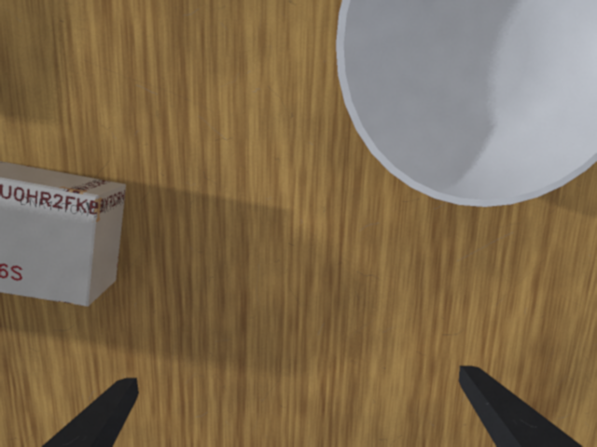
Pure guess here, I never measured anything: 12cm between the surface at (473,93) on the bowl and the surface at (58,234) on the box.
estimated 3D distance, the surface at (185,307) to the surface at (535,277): 18.9cm
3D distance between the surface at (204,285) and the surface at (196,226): 3.2cm
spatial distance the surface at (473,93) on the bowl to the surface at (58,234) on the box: 19.8cm
